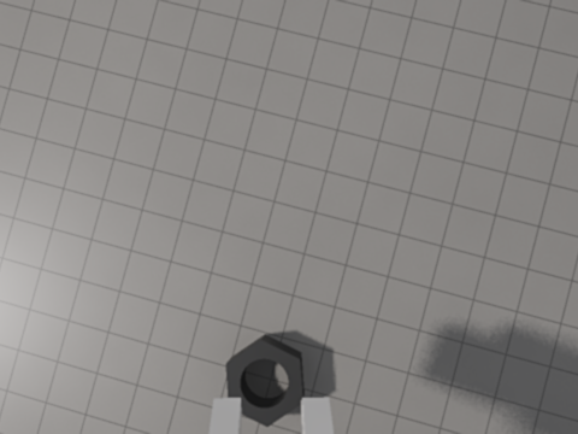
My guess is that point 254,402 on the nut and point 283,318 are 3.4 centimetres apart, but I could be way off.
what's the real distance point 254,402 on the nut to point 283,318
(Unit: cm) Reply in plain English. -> It comes to 3.1 centimetres.
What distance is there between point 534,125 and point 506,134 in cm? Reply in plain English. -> About 1 centimetre, straight-line.
